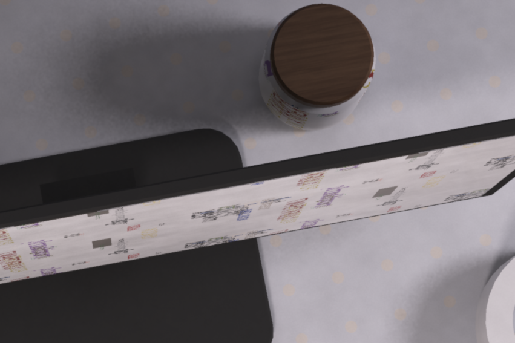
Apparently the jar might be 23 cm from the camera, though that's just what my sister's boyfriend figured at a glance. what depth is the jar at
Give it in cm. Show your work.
Physical span ≈ 7.3 cm
Edges: (266, 44), (366, 89)
Apparent span = sqrt((366 - 266)^2 + (89 - 44)^2) = 110 px
Focal length ≈ 2310 px
Distance from the camera = focal length * physical span / apparent span = 2310 * 7.3 / 110 = 153.3 cm
